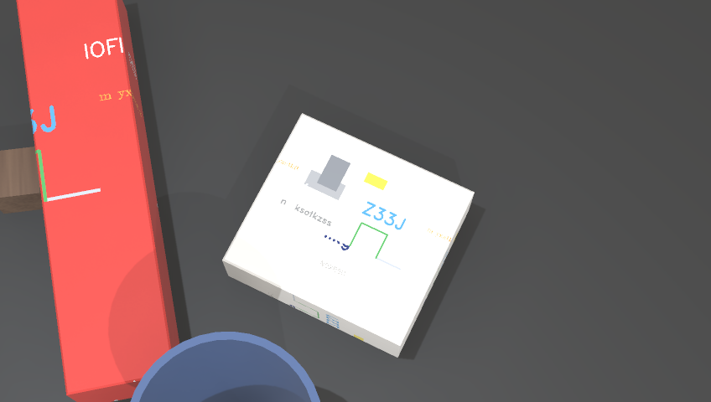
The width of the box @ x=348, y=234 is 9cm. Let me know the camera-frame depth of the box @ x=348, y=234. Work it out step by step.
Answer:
Real span = 9.0 cm (your figure)
Opposite edges: (260, 190), (437, 275)
Apparent span = sqrt((437 - 260)**2 + (275 - 190)**2) = 196 px
Focal length ~ 1170 px
Distance from the camera = focal length * real span / apparent span = 1170 * 9.0 / 196 = 53.7 cm
